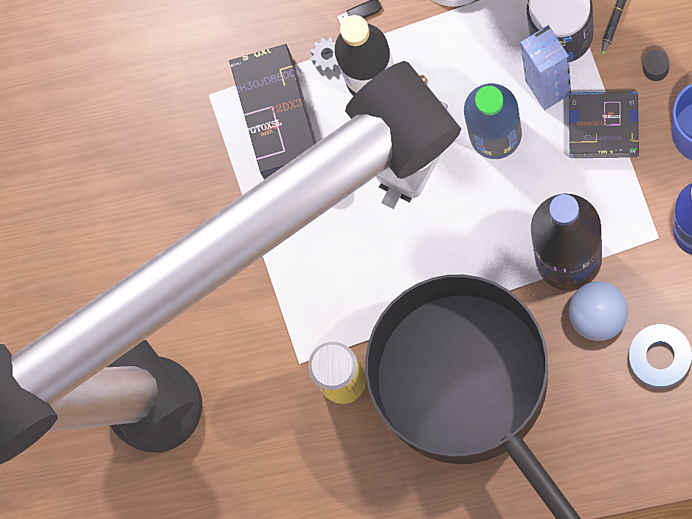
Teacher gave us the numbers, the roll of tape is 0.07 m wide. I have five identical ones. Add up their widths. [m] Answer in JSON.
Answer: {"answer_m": 0.35}
